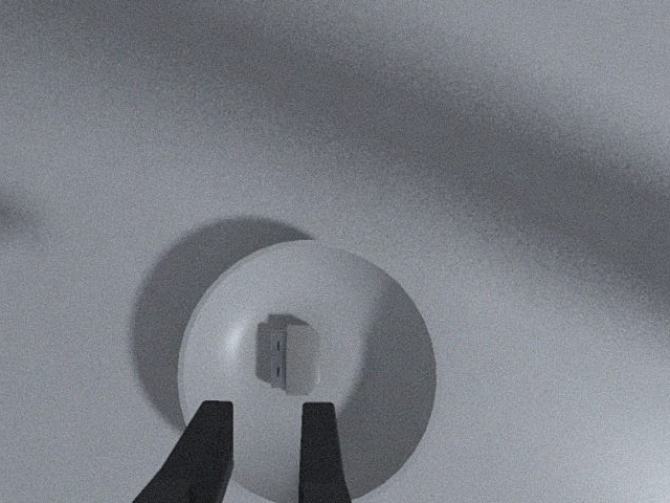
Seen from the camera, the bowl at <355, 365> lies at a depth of 223 mm.
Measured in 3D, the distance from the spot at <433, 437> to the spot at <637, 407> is 114 mm.
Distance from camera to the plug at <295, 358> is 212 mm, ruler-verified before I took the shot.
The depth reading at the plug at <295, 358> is 212 mm.
